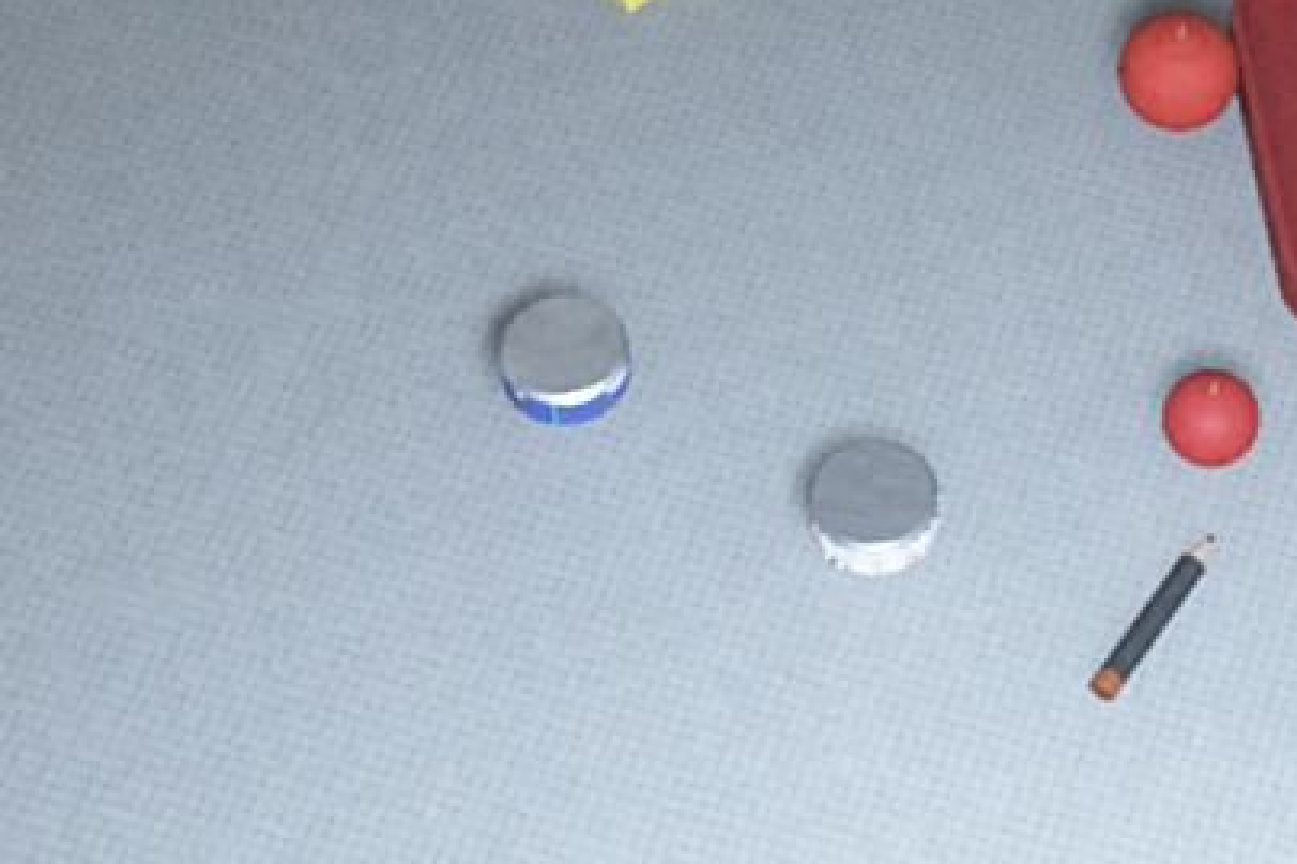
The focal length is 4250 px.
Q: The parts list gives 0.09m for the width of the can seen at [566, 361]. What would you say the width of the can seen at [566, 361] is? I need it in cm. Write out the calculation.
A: Physical size ≈ 9.0 cm (given)
No estimate is needed, so the answer is 9.0 cm.
